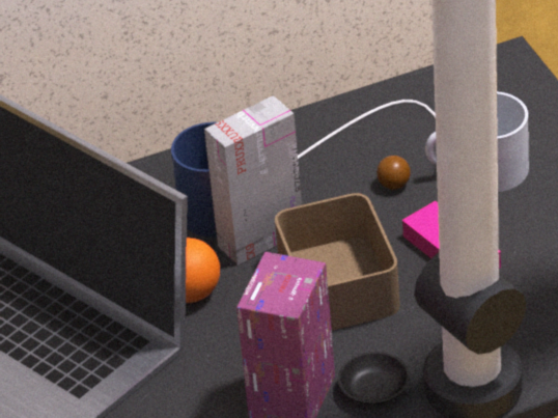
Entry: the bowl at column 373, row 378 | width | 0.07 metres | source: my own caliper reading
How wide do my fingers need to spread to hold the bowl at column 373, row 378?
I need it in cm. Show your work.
Actual size = 7.0 cm (as stated)
There's nothing to calculate: the width is 7.0 cm.
